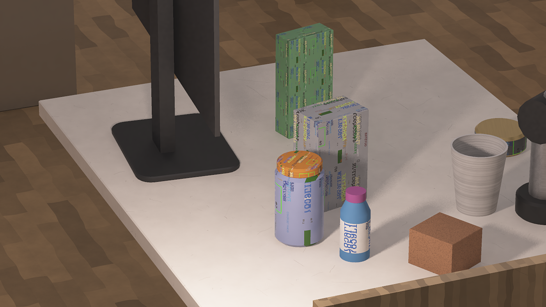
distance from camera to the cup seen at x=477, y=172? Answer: About 351 cm.
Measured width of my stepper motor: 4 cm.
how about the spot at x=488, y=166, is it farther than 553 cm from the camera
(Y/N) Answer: N.
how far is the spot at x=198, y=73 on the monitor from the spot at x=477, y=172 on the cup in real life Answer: About 45 cm.
